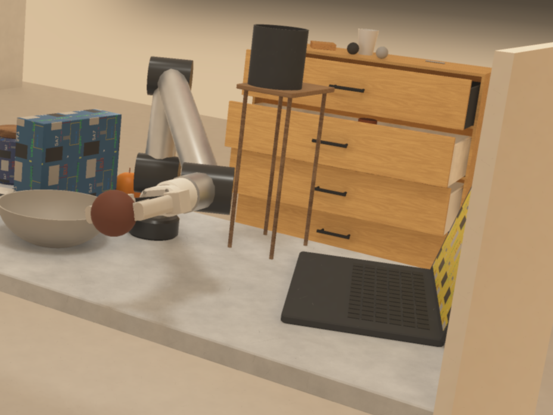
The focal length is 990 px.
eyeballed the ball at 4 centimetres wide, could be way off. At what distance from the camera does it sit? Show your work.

True size ≈ 5.1 cm
Edges: (90, 213), (133, 213)
Apparent size = 133 − 90 = 43 px
Distance from the camera = focal length × true size / apparent size = 990 × 5.1 / 43 = 117.4 cm
